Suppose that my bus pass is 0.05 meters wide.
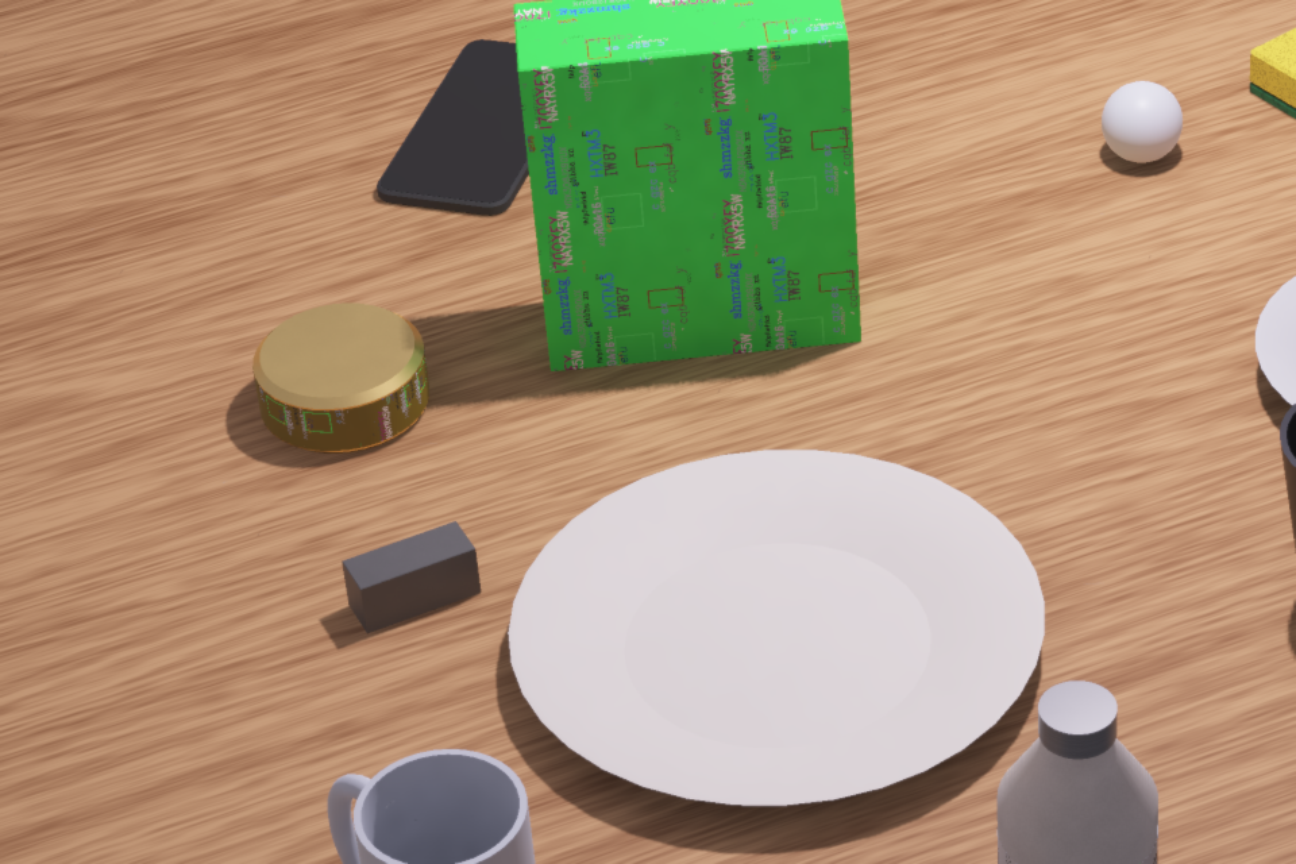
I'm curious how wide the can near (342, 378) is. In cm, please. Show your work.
Depth ≈ 182.4 cm
Edges: (256, 392), (425, 364)
Apparent span = √((425 − 256)² + (392 − 364)²) = 171 px
Focal length ≈ 3720 px
True span = depth × apparent span ÷ focal length = 182.4 × 171 ÷ 3720 = 8.4 cm
